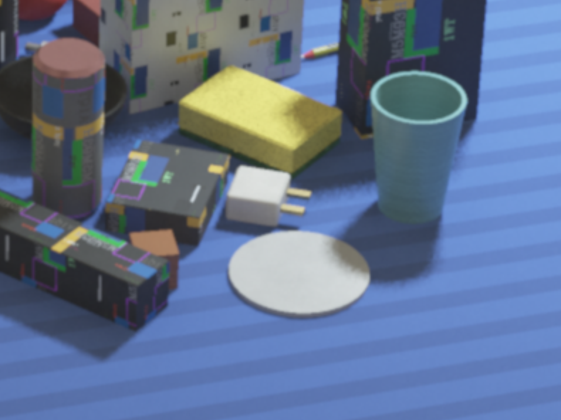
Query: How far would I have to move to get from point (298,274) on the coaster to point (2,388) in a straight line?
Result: 0.26m
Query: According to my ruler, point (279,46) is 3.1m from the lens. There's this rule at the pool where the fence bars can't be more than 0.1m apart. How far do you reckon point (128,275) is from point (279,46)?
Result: 0.35m
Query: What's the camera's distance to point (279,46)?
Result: 3.1m
